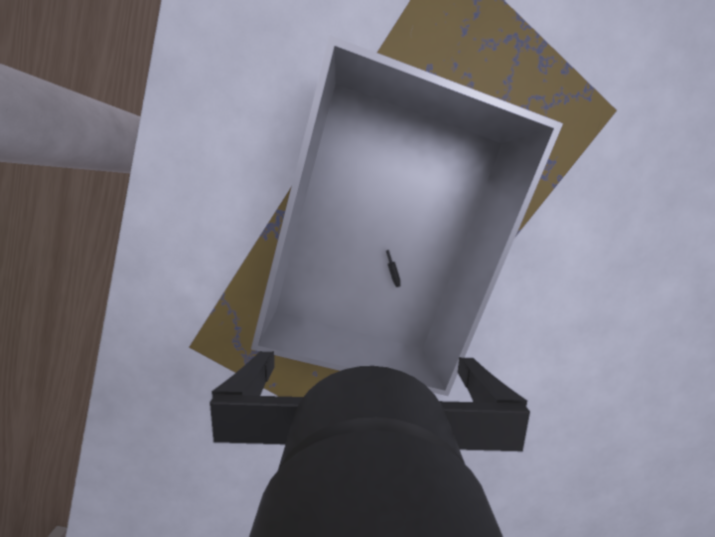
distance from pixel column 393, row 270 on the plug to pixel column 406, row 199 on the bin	0.07 meters
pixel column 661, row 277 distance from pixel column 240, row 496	0.55 meters
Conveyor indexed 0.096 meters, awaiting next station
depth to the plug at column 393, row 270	0.3 meters
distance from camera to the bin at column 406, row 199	0.3 meters
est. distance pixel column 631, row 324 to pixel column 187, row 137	0.5 meters
